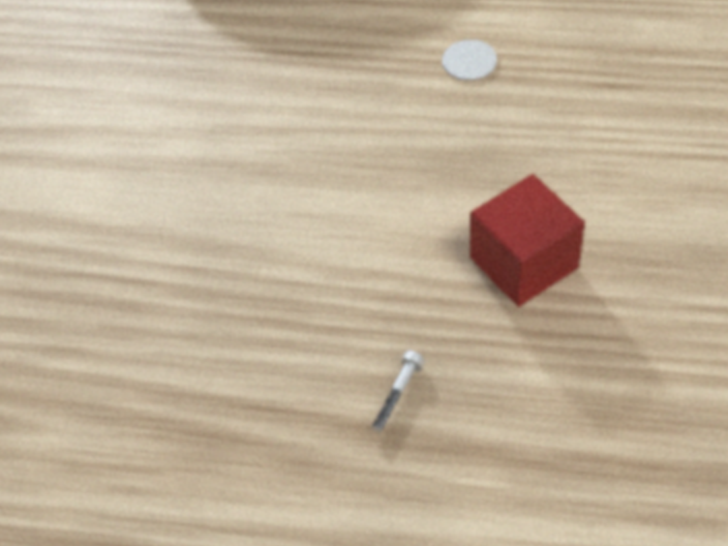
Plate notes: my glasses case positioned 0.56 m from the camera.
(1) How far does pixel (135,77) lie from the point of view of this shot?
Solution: About 0.483 m.
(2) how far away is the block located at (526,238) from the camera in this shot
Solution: About 0.383 m.
